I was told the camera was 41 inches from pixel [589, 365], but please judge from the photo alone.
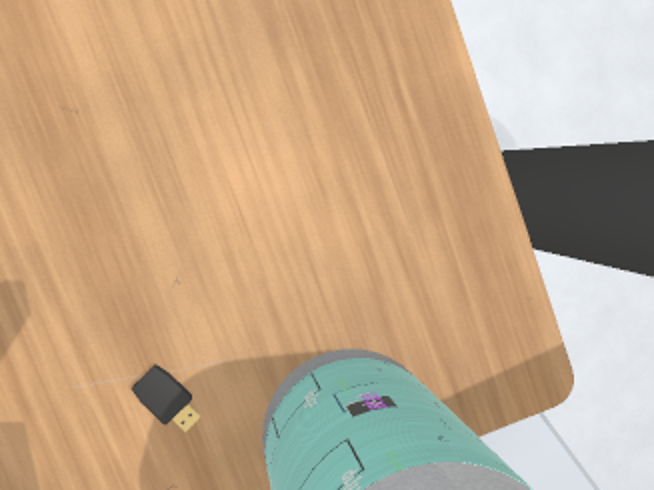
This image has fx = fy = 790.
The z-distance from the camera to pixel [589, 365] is 44.6 inches.
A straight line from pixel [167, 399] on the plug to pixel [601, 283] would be 37.5 inches long.
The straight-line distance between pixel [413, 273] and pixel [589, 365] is 36.2 inches.
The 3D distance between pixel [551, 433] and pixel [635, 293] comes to 35.2 inches.
